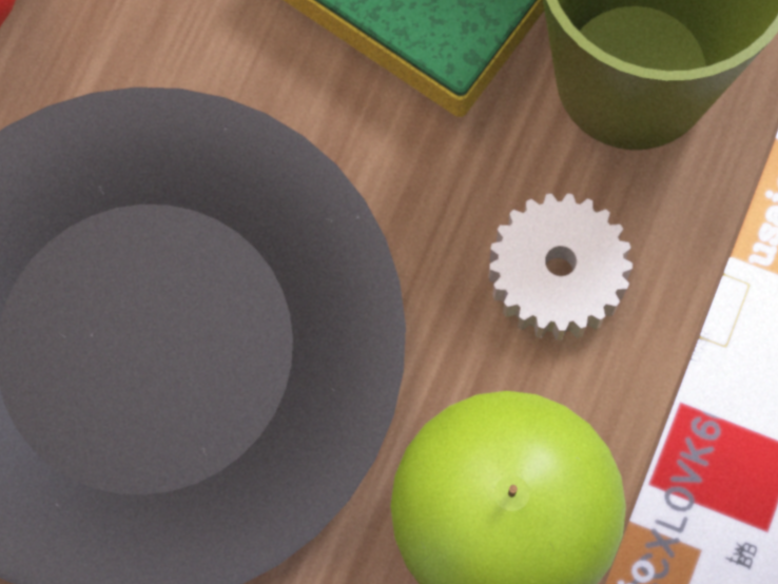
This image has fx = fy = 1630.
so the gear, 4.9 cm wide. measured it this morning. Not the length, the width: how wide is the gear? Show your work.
Actual span = 4.9 cm, as given
No estimate is needed, so the answer is 4.9 cm.
